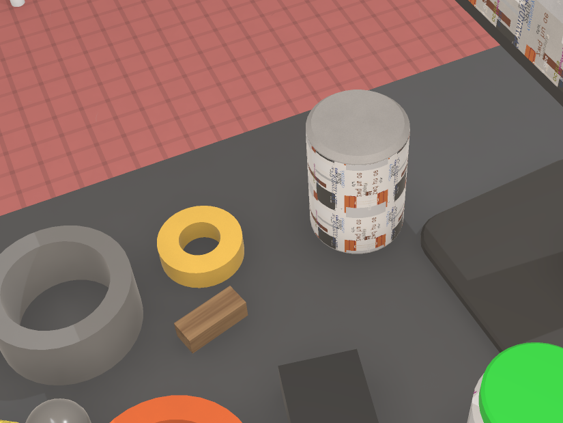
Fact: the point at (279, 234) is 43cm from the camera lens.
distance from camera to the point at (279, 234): 43cm
